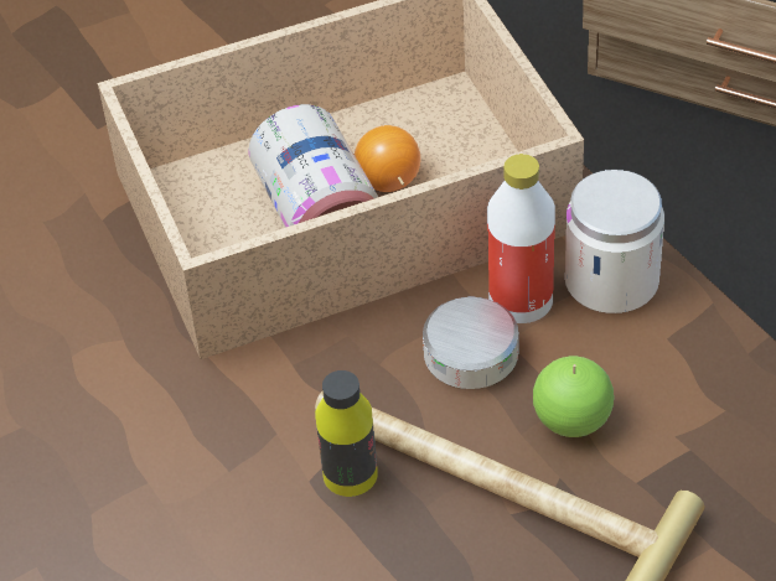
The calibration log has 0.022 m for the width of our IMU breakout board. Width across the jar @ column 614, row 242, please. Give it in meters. 0.08
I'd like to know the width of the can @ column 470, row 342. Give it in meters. 0.08
